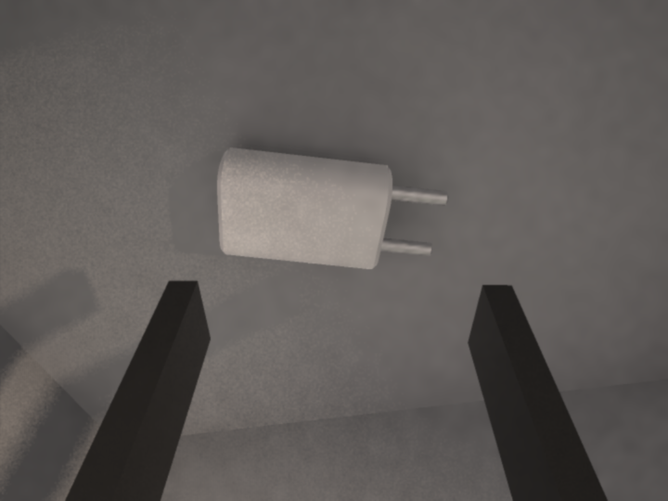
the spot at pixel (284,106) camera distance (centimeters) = 13
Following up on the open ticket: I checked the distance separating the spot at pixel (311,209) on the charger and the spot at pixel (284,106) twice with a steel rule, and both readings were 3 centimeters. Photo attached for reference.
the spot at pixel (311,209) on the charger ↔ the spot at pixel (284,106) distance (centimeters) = 3
